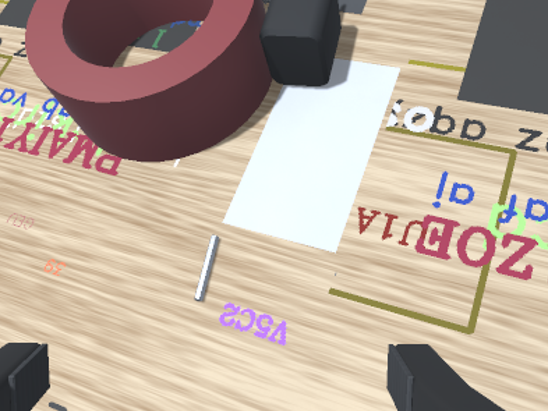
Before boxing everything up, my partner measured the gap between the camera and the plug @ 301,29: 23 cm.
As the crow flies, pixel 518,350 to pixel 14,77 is 27 cm.
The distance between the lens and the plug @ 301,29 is 23 cm.
